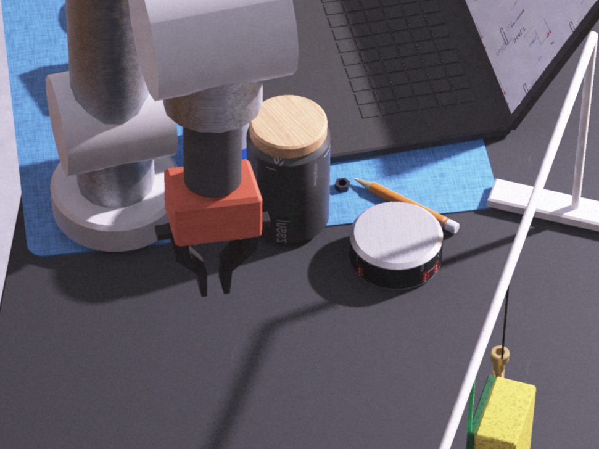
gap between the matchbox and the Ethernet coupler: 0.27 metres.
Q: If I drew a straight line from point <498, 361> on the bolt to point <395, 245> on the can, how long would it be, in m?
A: 0.24 metres
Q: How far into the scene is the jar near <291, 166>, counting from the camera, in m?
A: 2.4 metres
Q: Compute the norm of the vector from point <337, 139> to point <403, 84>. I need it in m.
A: 0.1 metres
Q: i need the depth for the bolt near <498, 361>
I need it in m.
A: 2.23 metres
